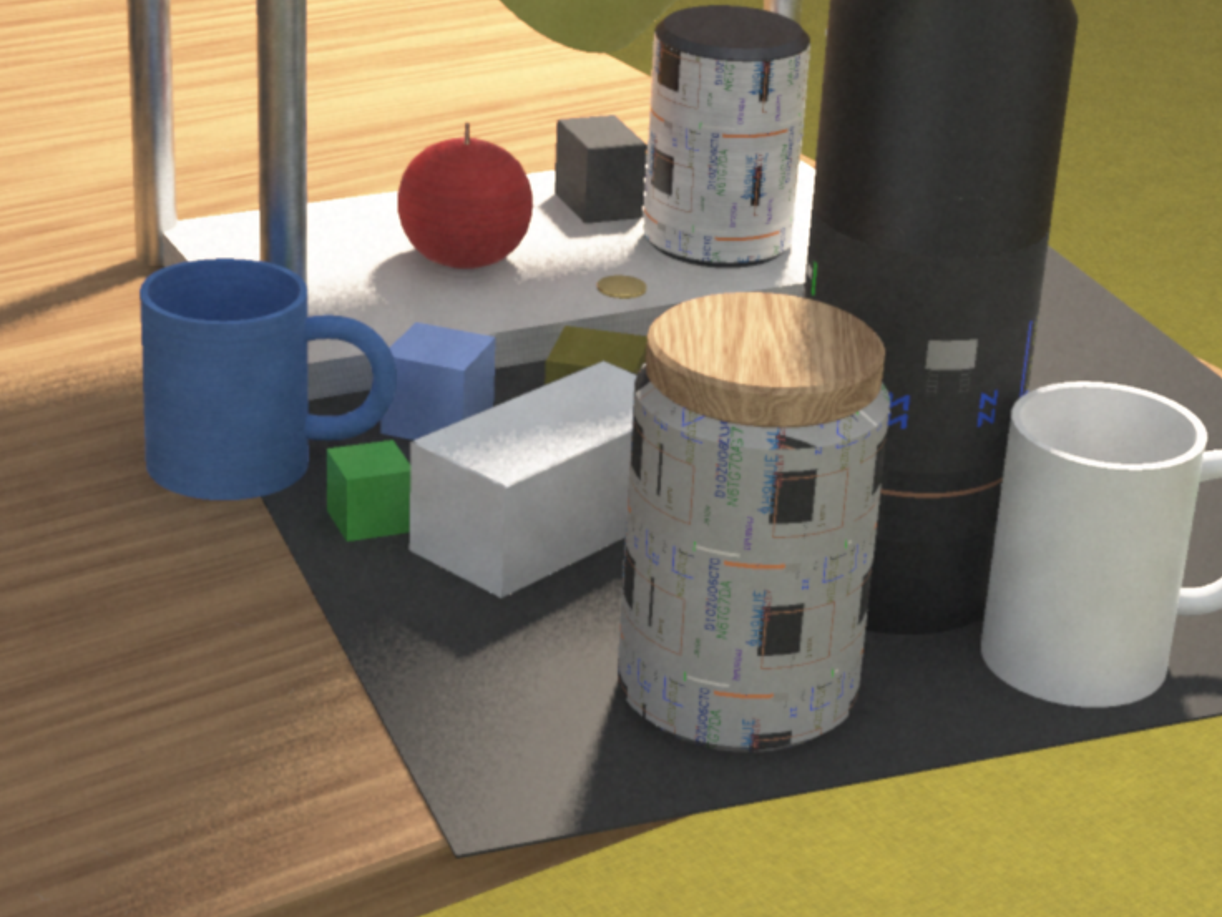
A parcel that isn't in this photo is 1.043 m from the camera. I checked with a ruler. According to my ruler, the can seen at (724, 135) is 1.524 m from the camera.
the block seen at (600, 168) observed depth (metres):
1.604
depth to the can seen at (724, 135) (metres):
1.524
